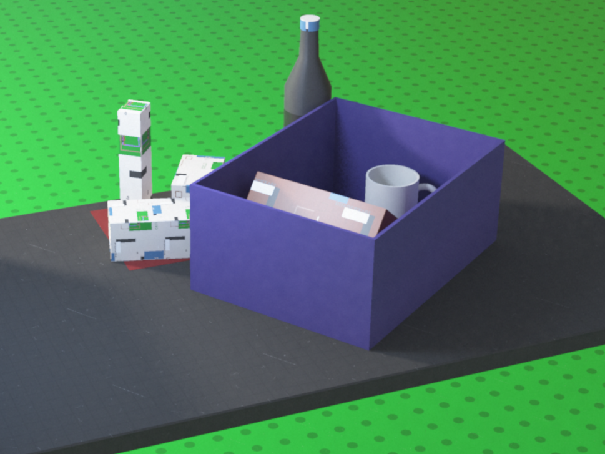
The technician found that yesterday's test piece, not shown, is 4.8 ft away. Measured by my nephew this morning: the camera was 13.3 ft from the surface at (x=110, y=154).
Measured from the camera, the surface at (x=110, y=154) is 13.3 ft away.
